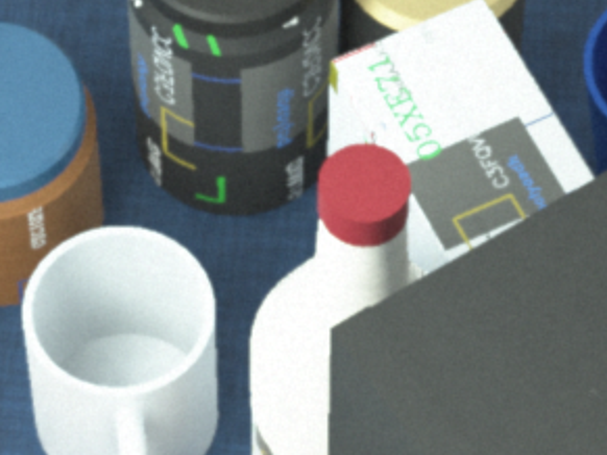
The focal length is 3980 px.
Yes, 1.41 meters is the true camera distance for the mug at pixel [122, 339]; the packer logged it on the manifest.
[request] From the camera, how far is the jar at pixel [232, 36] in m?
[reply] ~1.33 meters
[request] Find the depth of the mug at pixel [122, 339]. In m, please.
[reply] 1.41 meters
